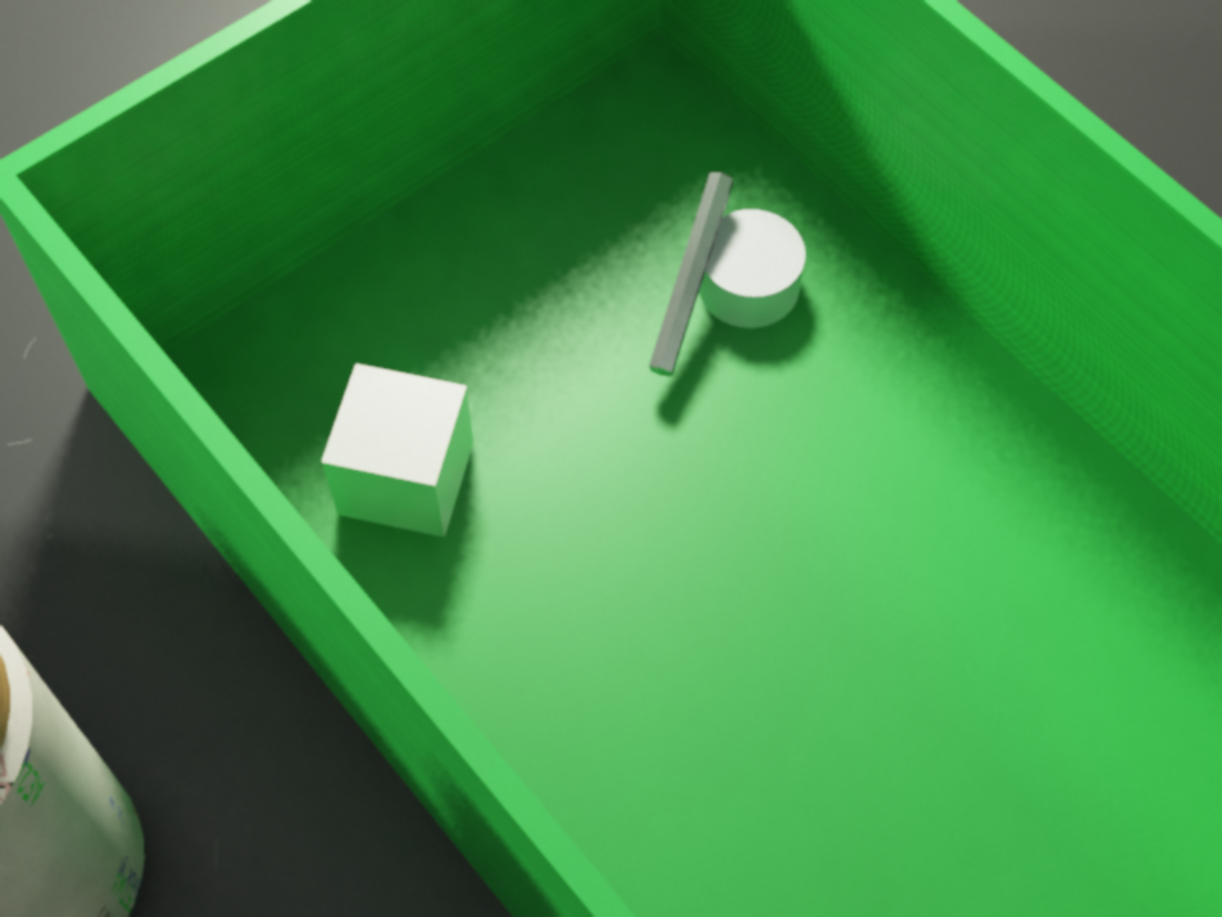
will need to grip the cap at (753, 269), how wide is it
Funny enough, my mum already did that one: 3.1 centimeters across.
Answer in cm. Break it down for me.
Real size ≈ 3.1 cm (given)
So the width is 3.1 cm.
